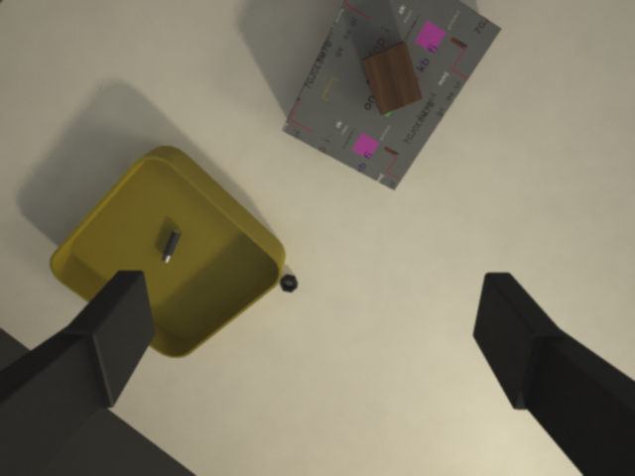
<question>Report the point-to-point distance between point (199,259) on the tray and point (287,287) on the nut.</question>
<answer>Measured point to point, point (199,259) on the tray and point (287,287) on the nut are 11.1 cm apart.</answer>
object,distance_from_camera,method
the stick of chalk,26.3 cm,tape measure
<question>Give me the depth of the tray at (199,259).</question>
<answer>In camera coordinates, the tray at (199,259) has a depth of 49.3 cm.</answer>
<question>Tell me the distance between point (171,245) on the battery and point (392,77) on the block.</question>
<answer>Measured in 3D, the distance from point (171,245) on the battery to point (392,77) on the block is 30.5 cm.</answer>
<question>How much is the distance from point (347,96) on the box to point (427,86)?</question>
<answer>Straight-line distance, point (347,96) on the box to point (427,86): 6.8 cm.</answer>
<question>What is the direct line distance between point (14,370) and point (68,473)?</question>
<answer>The 3D distance between point (14,370) and point (68,473) comes to 59.4 cm.</answer>
